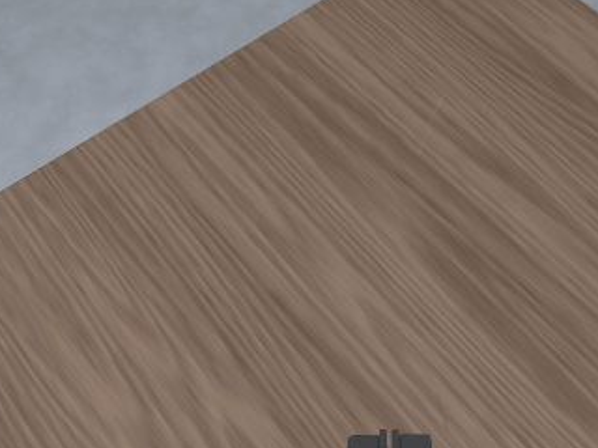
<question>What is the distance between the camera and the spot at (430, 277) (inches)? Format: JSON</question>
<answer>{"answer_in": 7.4}</answer>
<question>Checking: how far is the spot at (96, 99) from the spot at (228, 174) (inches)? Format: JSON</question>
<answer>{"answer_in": 49.1}</answer>
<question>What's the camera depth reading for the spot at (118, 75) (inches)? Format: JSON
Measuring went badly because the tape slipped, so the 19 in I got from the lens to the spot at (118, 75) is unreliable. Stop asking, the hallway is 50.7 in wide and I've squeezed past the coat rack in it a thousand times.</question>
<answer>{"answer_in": 55.2}</answer>
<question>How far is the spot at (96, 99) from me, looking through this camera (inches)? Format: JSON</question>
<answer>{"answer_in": 54.2}</answer>
